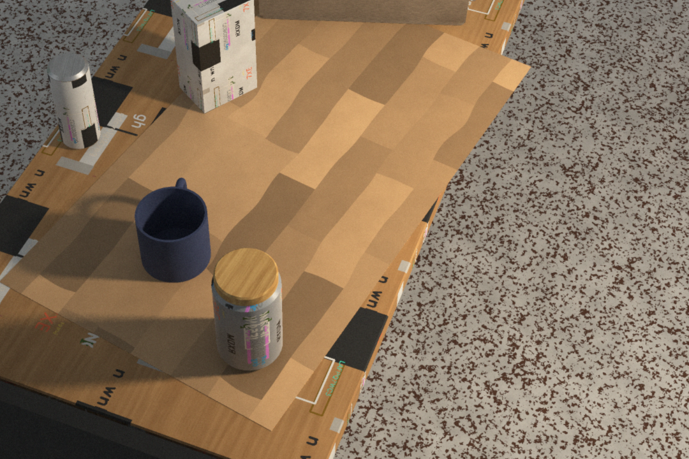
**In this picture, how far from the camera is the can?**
5.2 ft

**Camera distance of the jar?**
4.4 ft

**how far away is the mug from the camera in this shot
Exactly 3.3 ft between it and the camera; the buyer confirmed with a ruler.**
3.3 ft

